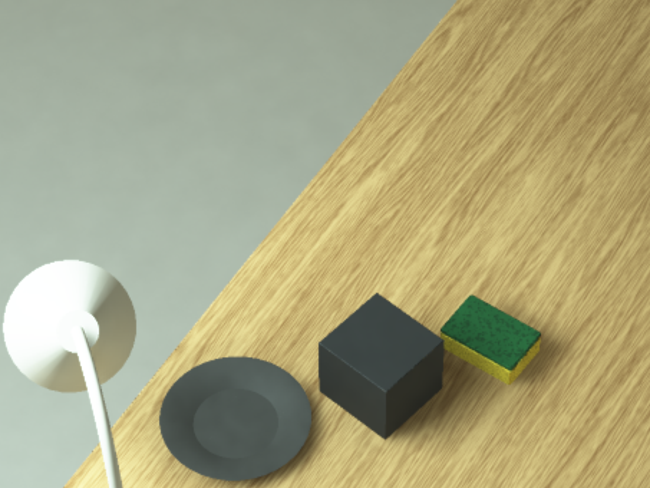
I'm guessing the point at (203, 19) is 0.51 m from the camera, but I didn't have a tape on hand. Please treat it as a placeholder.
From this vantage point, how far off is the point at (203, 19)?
4.19 m
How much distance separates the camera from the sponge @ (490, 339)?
2.64 m
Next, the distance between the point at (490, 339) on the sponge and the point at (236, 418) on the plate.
0.28 m
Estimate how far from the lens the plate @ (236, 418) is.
2.62 m
